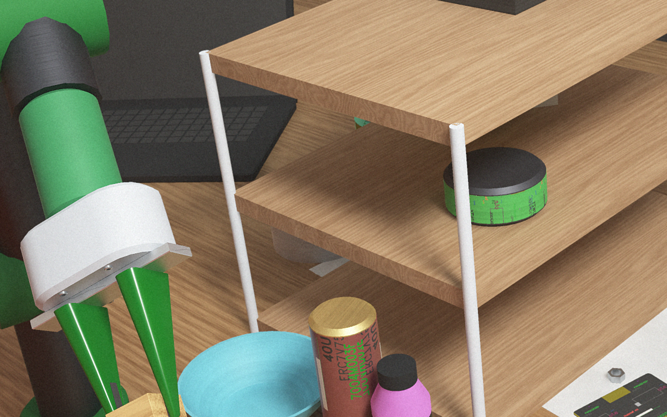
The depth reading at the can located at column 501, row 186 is 933 mm.
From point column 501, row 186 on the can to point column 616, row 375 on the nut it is 208 mm.
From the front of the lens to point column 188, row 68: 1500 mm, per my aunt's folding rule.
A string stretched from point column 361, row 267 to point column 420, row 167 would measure 150 mm.
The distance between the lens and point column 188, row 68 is 1500 mm.
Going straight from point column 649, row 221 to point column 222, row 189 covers 469 mm.
